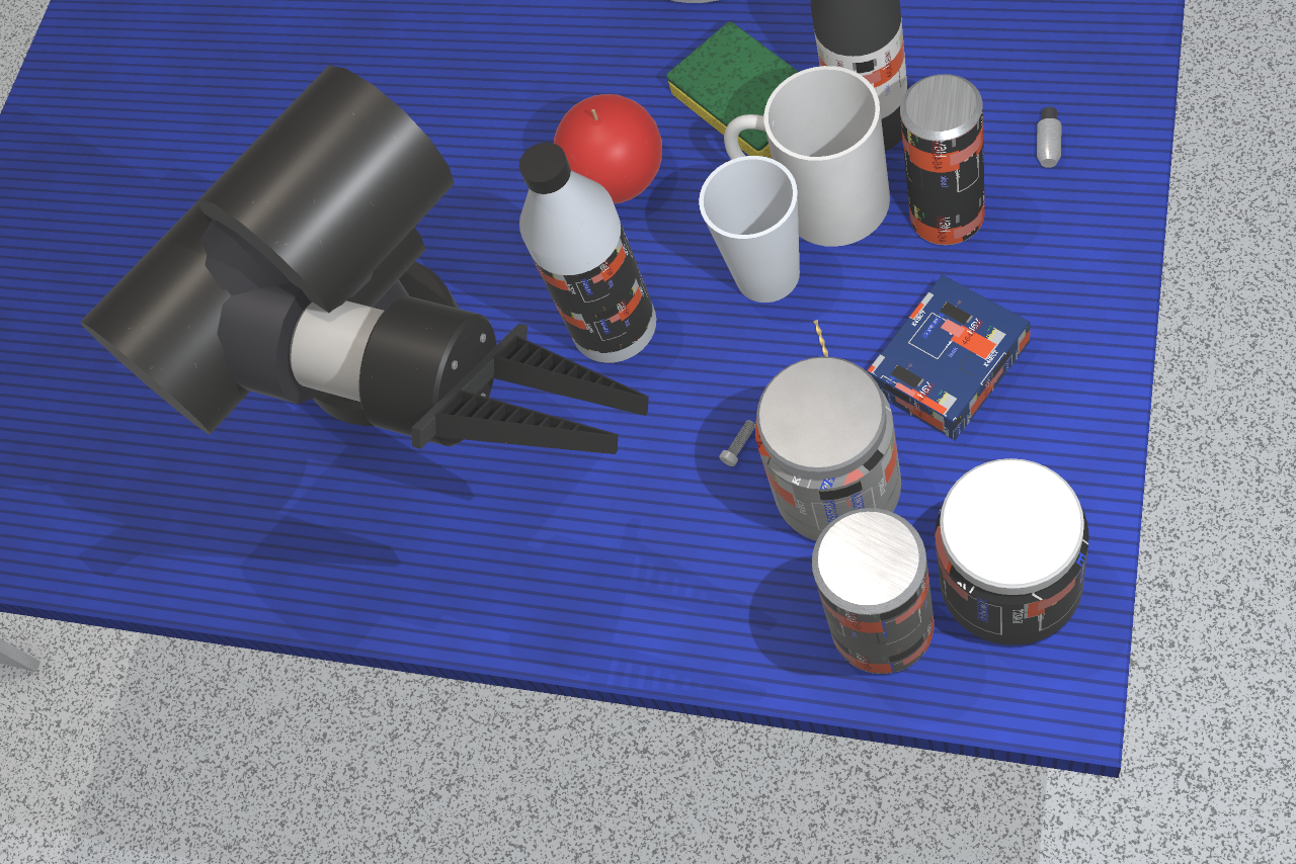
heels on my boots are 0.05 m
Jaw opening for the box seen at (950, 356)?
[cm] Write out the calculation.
Distance from the camera ≈ 107.4 cm
Edge pixels: (906, 322), (994, 388)
Apparent size = √((994 - 906)² + (388 - 322)²) = 110 px
Focal length ≈ 1590 px
True size = distance from the camera × apparent size / focal length = 107.4 × 110 / 1590 = 7.4 cm
